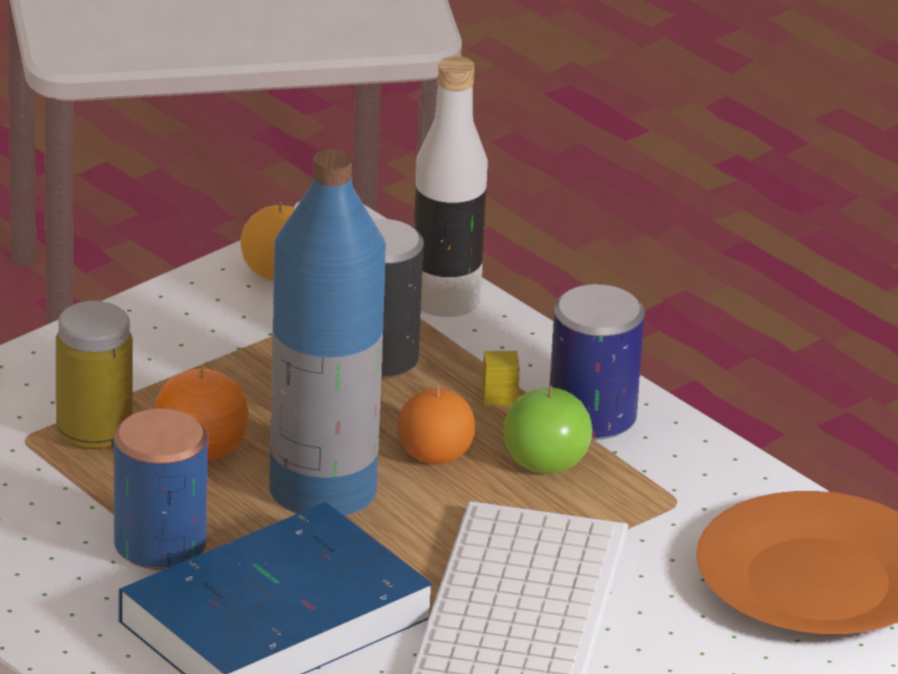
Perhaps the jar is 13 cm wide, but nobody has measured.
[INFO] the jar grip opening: 6 cm.
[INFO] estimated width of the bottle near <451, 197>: 6 cm.
